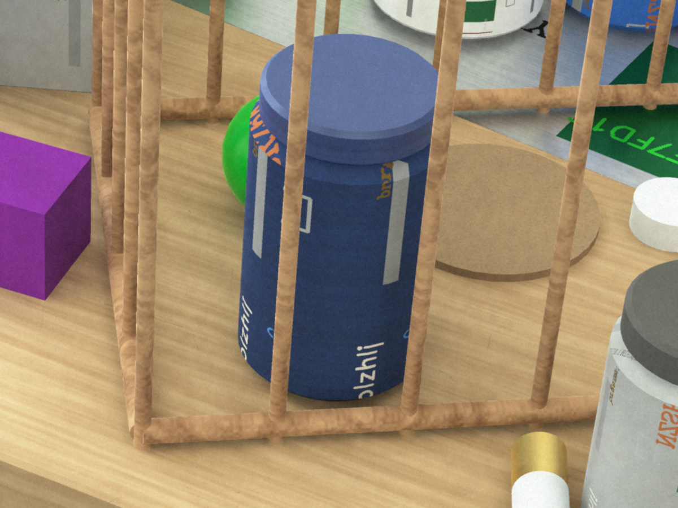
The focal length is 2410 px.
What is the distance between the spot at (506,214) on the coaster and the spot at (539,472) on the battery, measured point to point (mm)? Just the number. 180
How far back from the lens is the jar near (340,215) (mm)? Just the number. 872
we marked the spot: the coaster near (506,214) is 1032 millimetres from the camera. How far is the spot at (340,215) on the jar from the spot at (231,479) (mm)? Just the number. 109
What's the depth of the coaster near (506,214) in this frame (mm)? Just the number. 1032
